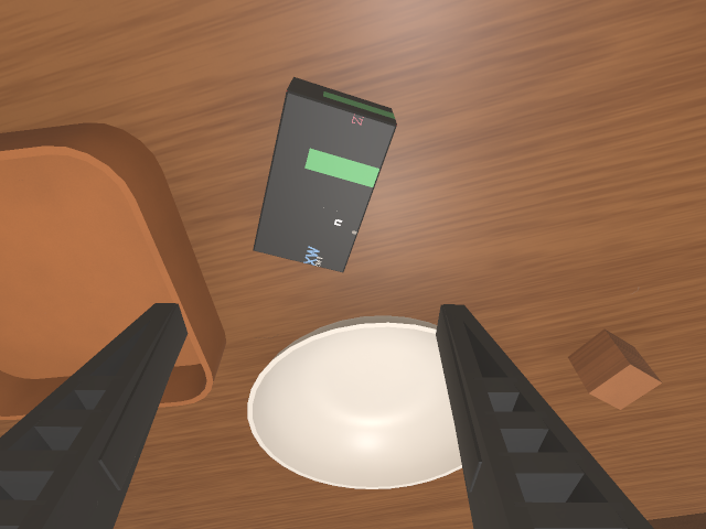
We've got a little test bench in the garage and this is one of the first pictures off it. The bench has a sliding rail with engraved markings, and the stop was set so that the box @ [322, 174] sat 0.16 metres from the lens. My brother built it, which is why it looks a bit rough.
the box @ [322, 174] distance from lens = 0.16 metres
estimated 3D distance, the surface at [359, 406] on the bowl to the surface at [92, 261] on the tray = 0.17 metres
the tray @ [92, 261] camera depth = 0.21 metres
